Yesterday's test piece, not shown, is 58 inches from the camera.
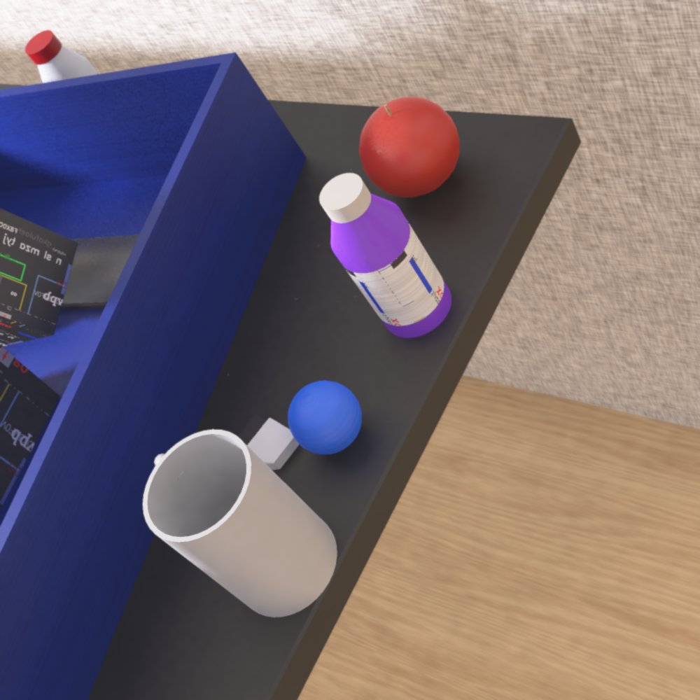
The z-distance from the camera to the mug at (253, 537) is 24.6 inches.
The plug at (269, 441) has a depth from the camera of 29.9 inches.
